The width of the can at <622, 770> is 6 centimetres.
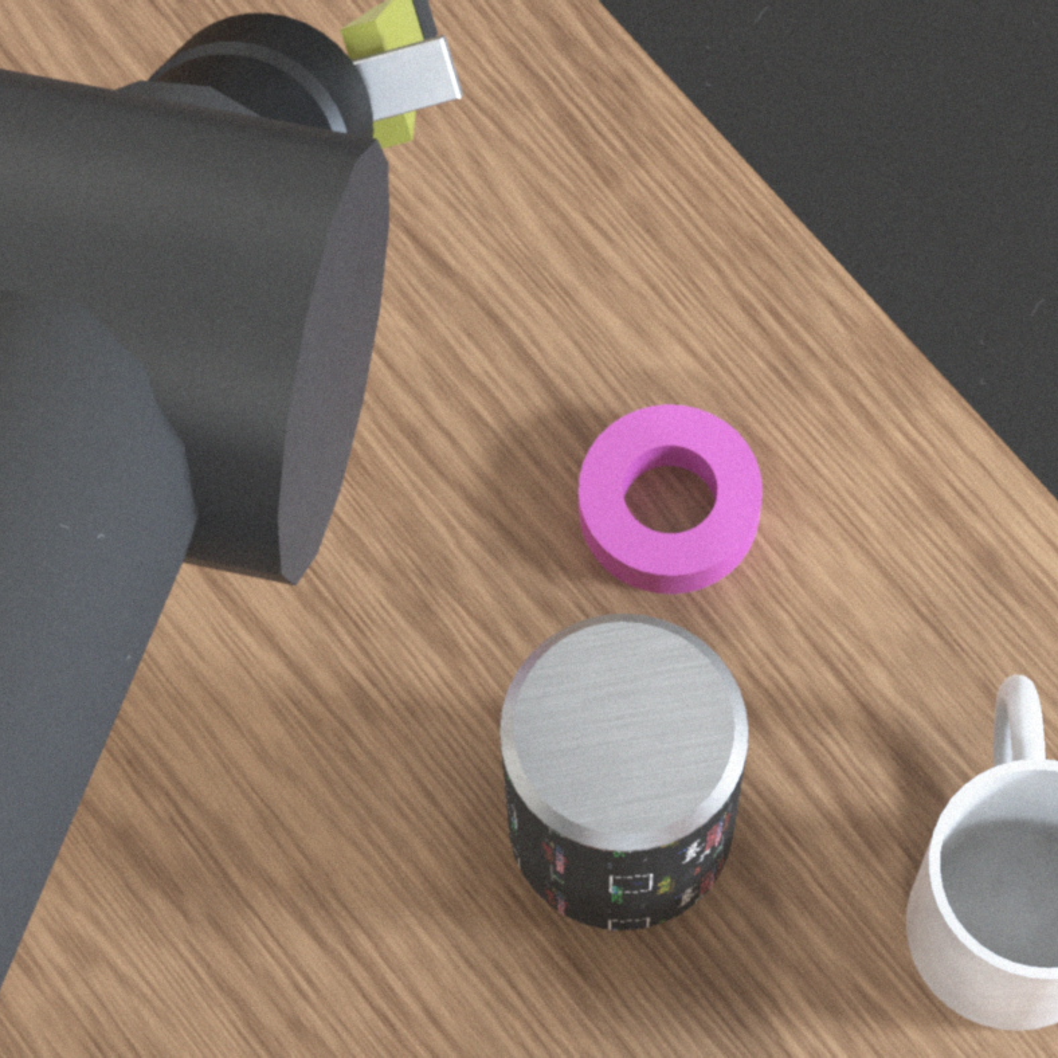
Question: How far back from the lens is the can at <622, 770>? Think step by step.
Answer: Real size = 6.0 cm, as given
Edges: (504, 772), (743, 772)
Apparent size = 743 - 504 = 239 px
Focal length ≈ 3210 px
Depth = focal length * real size / apparent size = 3210 * 6.0 / 239 = 80.6 cm
